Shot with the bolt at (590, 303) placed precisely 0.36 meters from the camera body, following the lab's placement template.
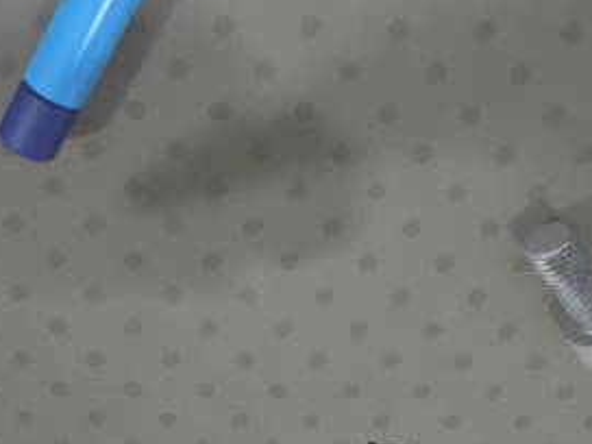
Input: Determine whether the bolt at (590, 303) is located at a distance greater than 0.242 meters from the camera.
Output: yep
